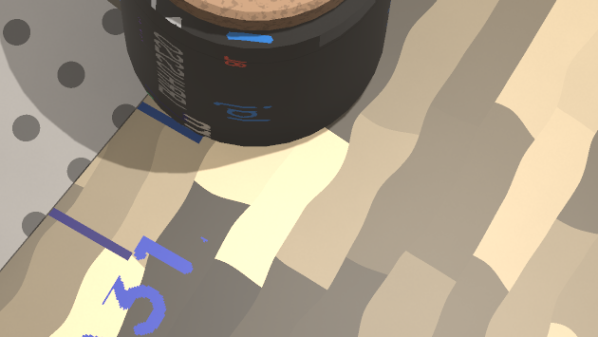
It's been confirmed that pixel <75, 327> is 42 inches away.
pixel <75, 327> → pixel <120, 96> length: 3.1 inches
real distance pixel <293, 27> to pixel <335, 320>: 5.7 inches
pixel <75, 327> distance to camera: 42 inches
